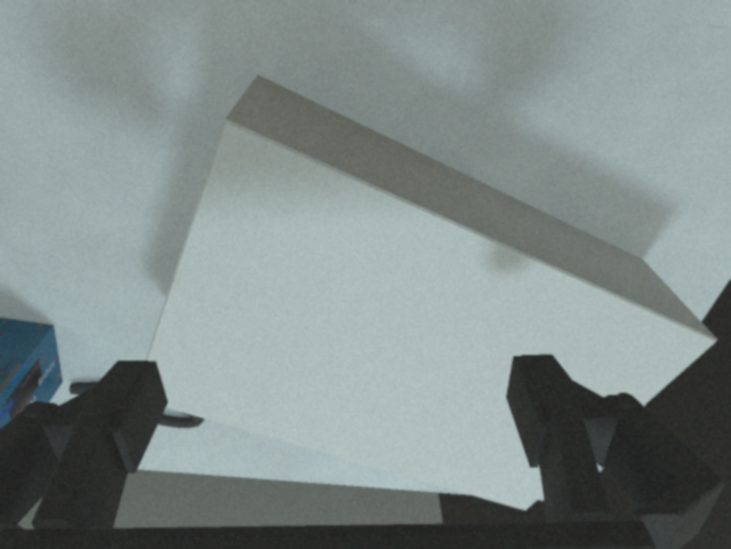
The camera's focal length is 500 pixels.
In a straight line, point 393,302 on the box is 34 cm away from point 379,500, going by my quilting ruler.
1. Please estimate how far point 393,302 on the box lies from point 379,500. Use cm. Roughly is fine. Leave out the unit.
34
